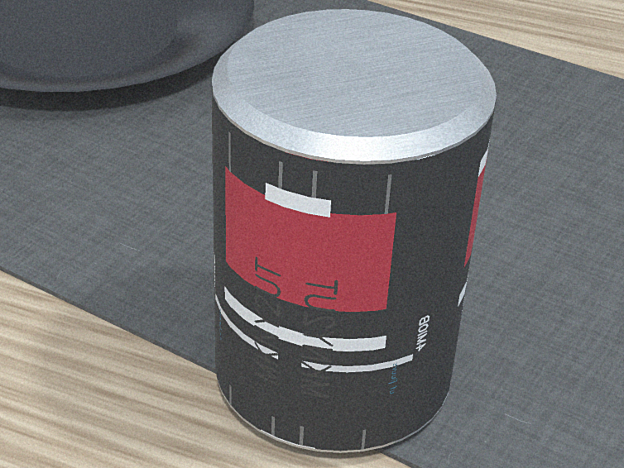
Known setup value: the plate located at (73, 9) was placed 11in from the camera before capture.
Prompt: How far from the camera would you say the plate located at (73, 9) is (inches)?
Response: 11in.

